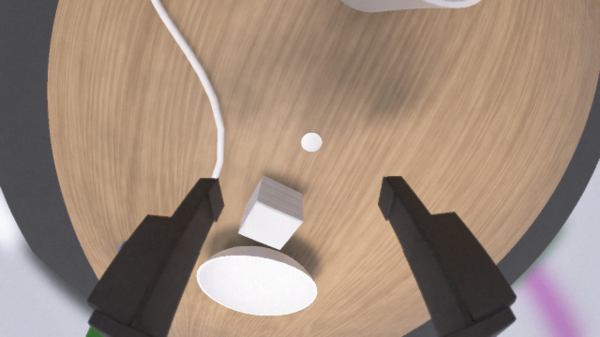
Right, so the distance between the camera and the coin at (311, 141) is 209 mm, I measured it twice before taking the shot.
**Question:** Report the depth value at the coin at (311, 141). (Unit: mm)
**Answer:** 209 mm

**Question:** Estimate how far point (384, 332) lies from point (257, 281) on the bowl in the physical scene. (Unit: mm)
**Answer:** ~497 mm

